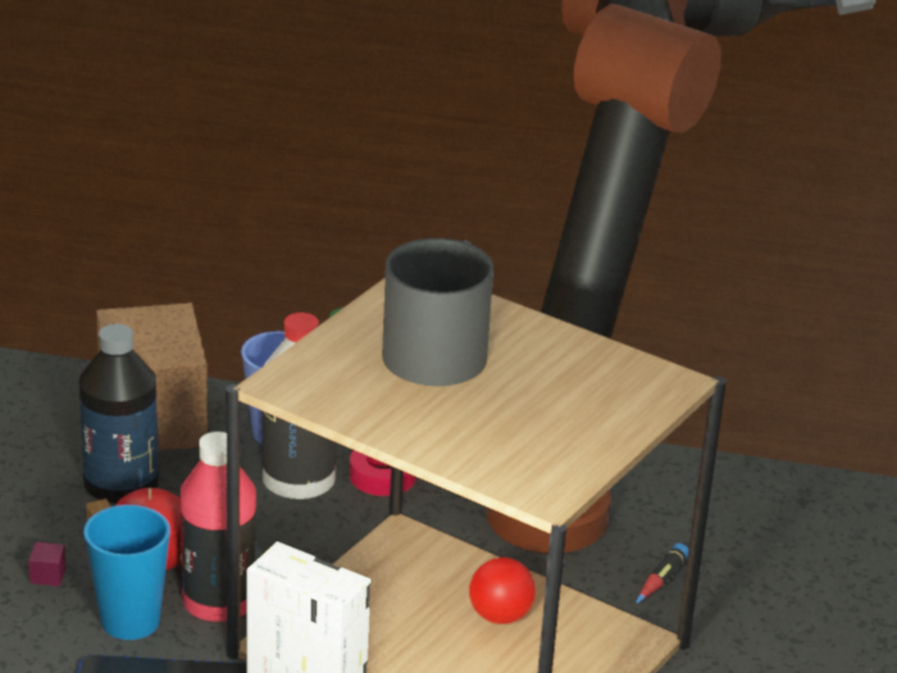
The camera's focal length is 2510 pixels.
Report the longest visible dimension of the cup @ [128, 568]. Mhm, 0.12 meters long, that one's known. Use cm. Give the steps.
Physical span ≈ 12.0 cm (from the question)
There's nothing to calculate: the length is 12.0 cm.
